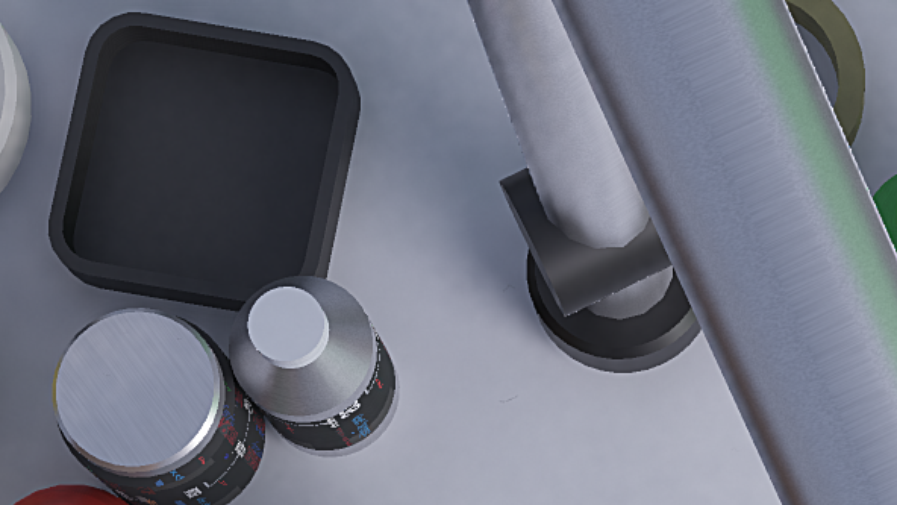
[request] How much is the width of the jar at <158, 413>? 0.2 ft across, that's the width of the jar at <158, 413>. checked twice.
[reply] 0.2 ft
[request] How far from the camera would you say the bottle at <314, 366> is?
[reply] 3.8 ft
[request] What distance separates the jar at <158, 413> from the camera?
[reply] 3.8 ft
